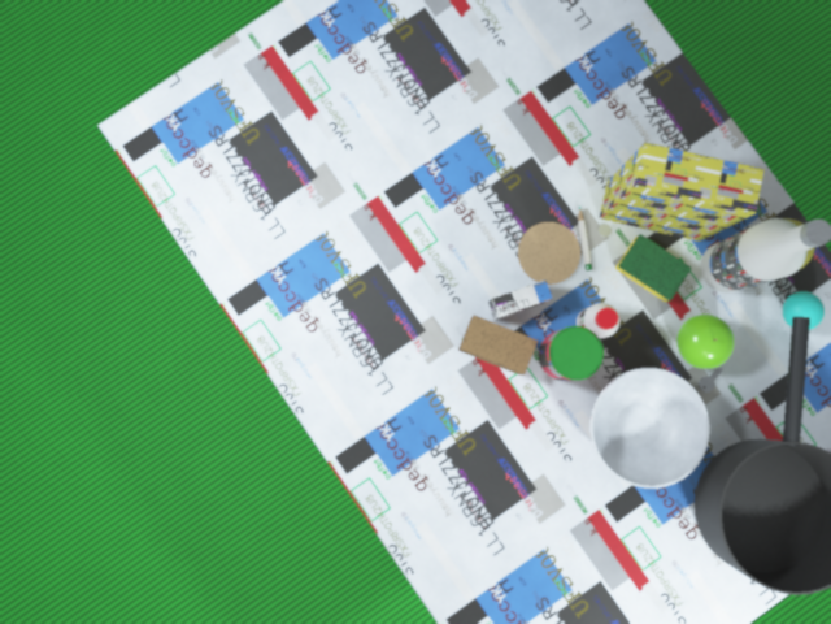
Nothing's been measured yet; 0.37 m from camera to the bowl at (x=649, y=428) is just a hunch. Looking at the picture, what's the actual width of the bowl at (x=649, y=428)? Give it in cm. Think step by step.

Depth ≈ 125.2 cm
Endpoints: (591, 428), (708, 428)
Size in the image = 708 − 591 = 117 px
Focal length ≈ 880 px
Actual size = depth × size in the image ÷ focal length = 125.2 × 117 ÷ 880 = 16.6 cm
